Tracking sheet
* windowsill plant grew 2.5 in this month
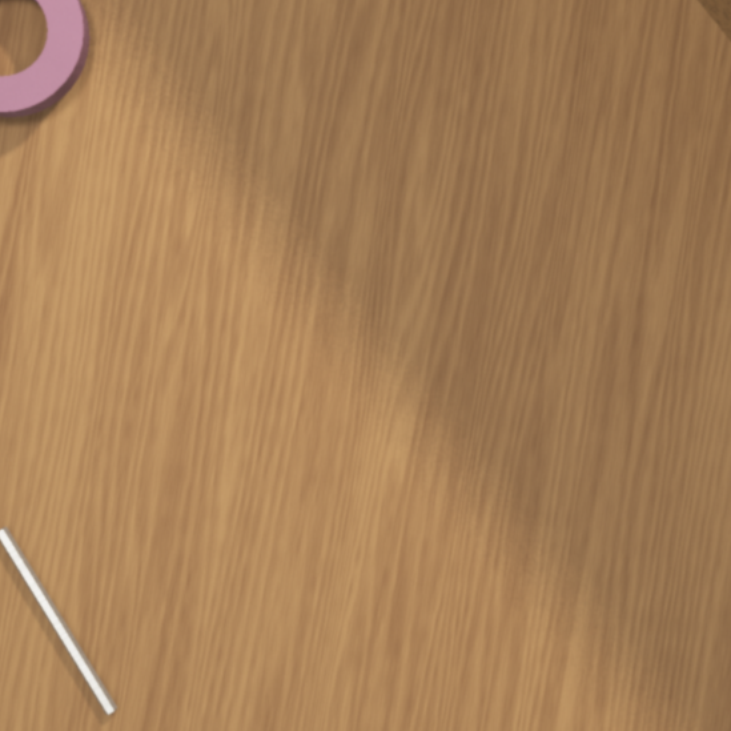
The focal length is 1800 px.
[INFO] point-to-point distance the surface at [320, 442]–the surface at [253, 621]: 2.7 in.
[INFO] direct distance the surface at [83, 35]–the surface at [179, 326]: 4.3 in.
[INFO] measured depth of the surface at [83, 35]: 24.3 in.
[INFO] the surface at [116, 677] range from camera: 25.4 in.
